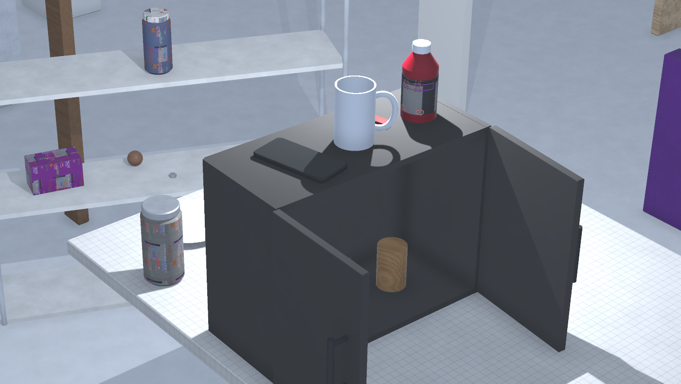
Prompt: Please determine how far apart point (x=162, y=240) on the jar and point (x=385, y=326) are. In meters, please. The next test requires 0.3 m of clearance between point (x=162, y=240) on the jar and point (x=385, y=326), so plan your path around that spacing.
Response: 0.4 m

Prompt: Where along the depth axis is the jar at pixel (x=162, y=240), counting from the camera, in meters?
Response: 2.5 m

